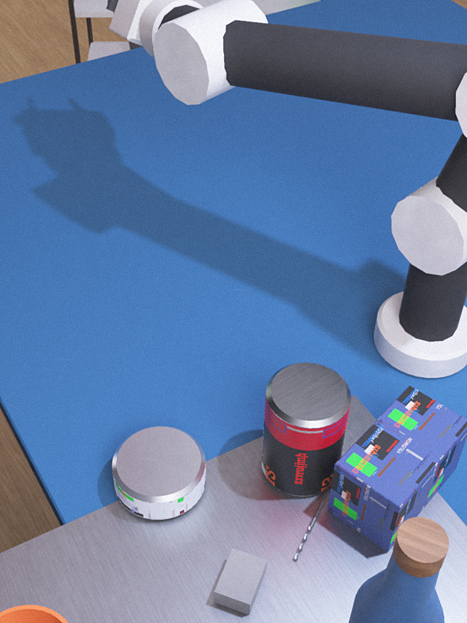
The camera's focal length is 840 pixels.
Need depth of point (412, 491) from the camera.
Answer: 698mm.
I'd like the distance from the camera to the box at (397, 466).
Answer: 716mm.
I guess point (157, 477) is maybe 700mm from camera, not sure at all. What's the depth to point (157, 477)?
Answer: 749mm.
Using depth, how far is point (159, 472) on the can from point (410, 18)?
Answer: 1069mm.
